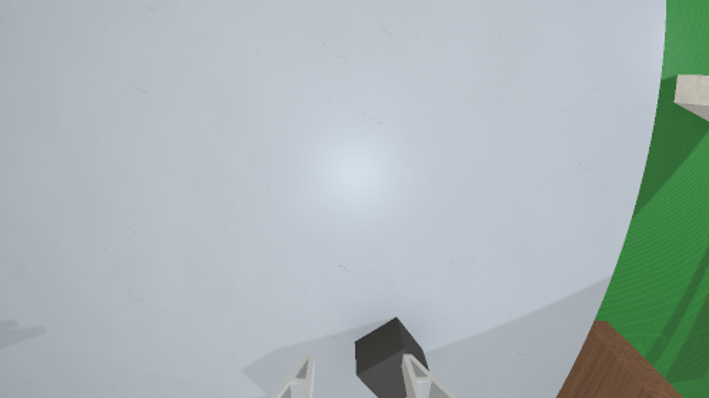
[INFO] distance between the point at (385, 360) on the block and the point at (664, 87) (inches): 59.5
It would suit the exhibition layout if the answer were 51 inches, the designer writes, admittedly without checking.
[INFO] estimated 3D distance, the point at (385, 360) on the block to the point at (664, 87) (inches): 59.5
